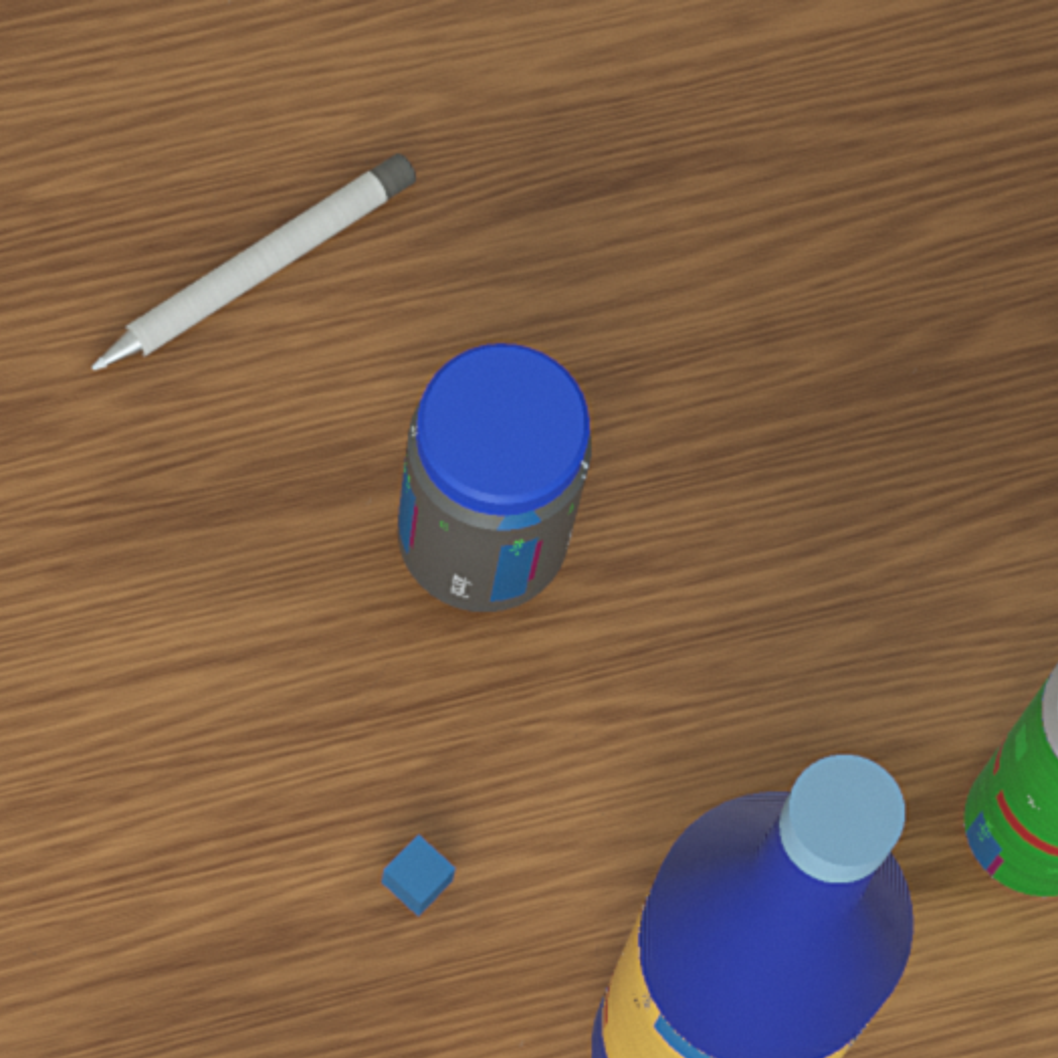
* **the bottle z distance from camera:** 1.01 m
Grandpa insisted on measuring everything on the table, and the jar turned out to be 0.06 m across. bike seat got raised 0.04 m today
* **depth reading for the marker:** 1.3 m
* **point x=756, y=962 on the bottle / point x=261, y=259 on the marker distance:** 0.4 m
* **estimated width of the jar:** 0.06 m
